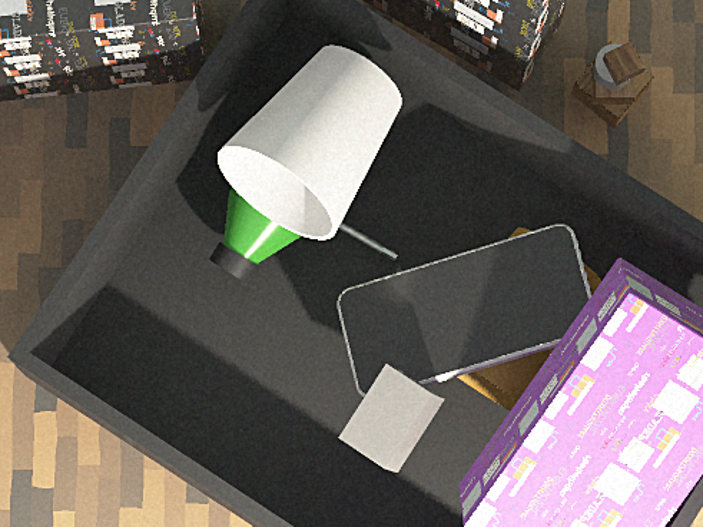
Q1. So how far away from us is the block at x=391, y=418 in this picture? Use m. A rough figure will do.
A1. approx. 2 m

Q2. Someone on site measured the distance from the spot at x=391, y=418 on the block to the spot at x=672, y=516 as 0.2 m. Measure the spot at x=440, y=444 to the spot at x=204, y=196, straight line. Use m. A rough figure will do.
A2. approx. 0.2 m

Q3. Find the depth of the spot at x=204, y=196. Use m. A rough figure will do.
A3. approx. 2.2 m

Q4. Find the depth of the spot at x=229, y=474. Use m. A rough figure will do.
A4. approx. 2.2 m

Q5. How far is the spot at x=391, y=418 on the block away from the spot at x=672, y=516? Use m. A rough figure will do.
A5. 0.2 m

